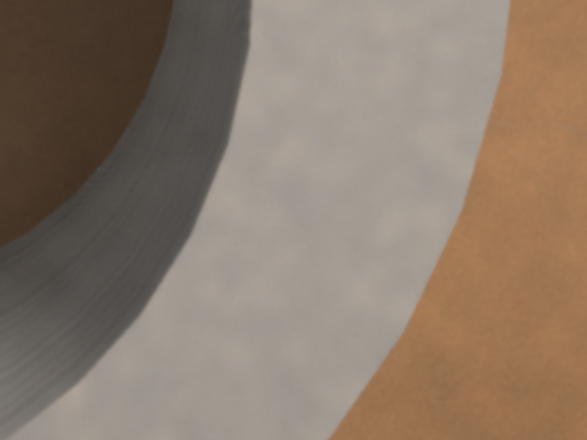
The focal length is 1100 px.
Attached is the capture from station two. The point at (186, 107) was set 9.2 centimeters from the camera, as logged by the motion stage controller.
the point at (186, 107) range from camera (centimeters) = 9.2
